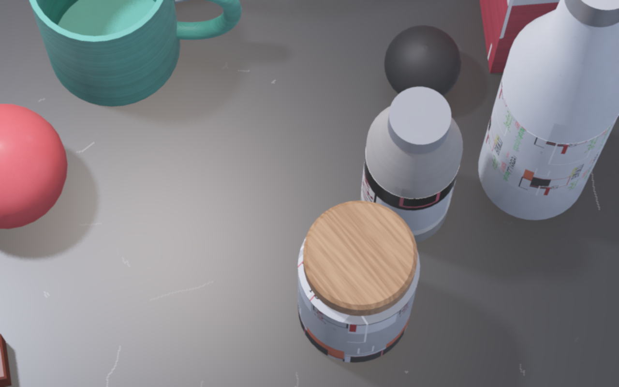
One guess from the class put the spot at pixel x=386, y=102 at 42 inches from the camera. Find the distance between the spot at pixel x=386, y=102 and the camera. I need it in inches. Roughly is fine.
37
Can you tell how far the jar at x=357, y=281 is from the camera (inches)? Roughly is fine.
31
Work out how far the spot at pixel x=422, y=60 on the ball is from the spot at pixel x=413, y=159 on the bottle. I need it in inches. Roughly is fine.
4
